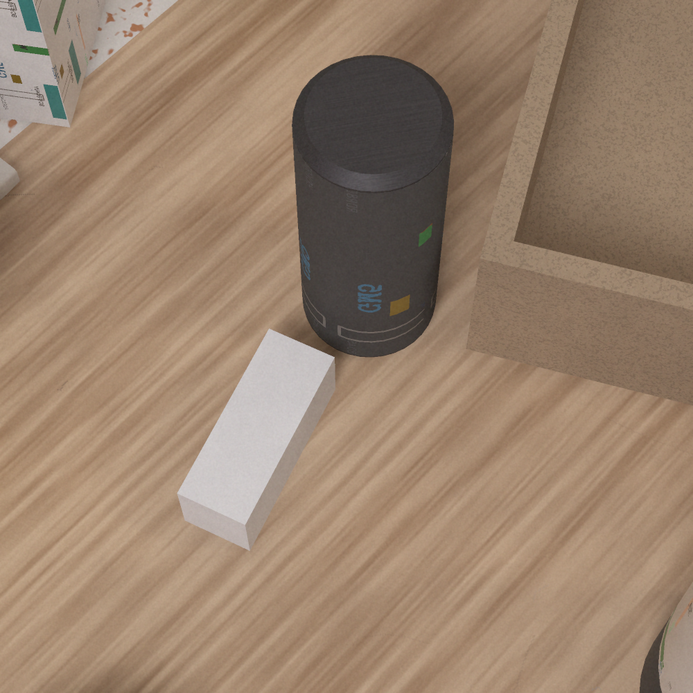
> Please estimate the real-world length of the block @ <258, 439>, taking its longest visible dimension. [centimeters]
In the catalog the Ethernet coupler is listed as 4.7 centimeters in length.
approx. 7.8 centimeters
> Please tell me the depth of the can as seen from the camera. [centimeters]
approx. 51.7 centimeters
